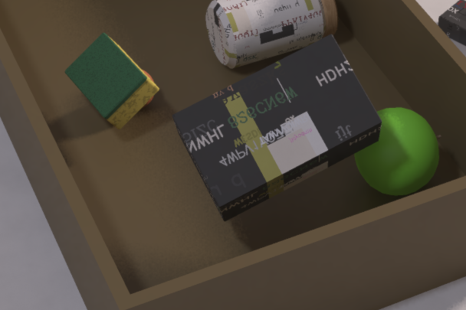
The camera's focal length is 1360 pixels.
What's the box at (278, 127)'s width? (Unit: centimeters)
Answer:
Approximately 10.6 cm
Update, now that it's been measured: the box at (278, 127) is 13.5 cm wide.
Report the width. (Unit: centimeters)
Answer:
13.5 cm
